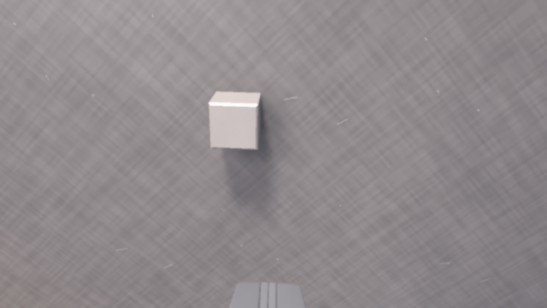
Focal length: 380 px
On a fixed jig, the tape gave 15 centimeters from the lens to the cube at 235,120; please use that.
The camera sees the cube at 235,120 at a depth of 15 centimeters.
